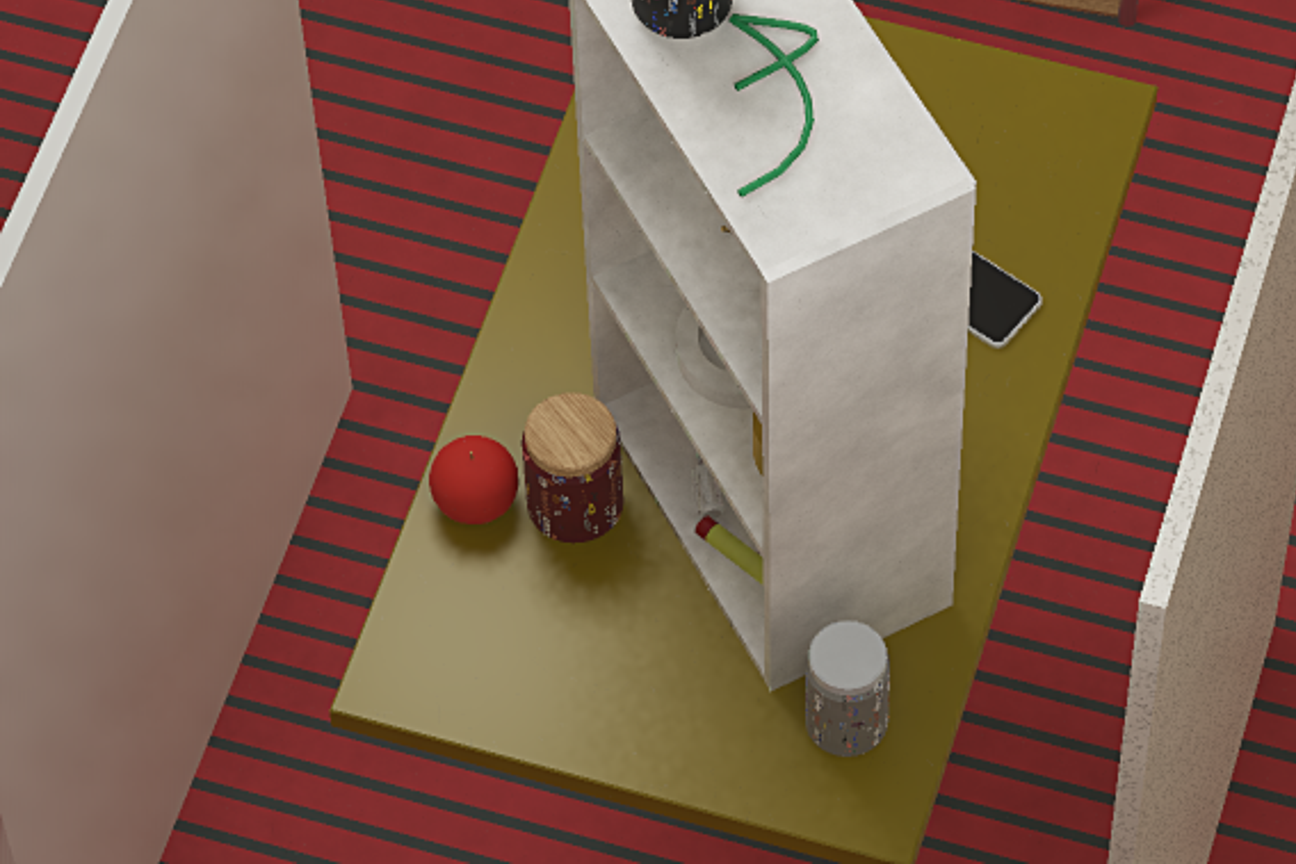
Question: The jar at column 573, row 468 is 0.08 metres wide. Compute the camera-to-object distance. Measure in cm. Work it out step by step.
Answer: Physical size = 8.0 cm (given)
Opposite edges: (525, 467), (621, 467)
Size in the image = 621 - 525 = 96 px
Focal length ≈ 4960 px
Depth = focal length * physical size / size in the image = 4960 * 8.0 / 96 = 413.3 cm
